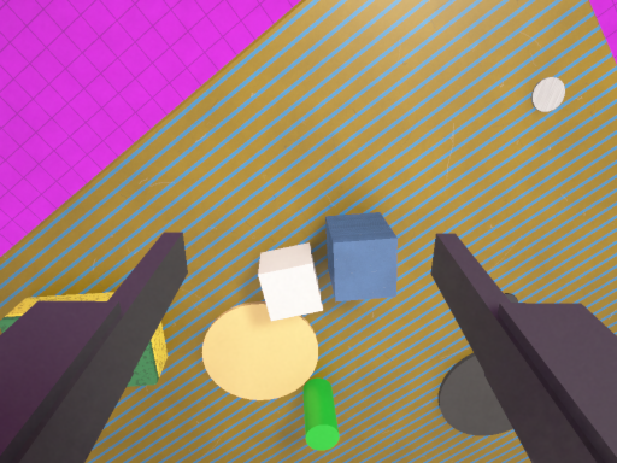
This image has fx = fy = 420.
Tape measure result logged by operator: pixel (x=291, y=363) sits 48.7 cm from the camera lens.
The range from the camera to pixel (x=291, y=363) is 48.7 cm.
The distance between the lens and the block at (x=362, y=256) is 37 cm.
